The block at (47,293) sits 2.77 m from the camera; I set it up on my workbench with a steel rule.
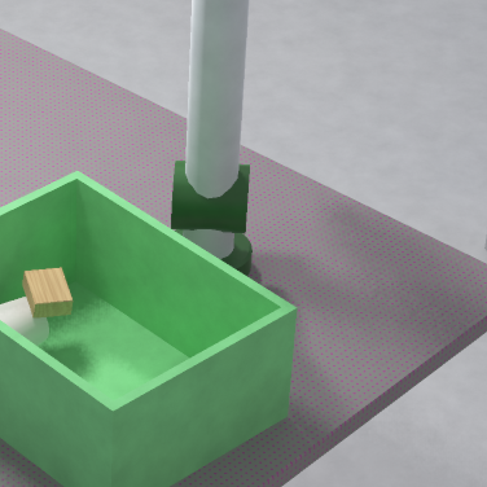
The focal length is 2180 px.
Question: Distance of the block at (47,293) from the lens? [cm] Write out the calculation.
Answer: Depth ≈ 277.0 cm (your figure)
There's nothing to calculate: the depth is 277.0 cm.
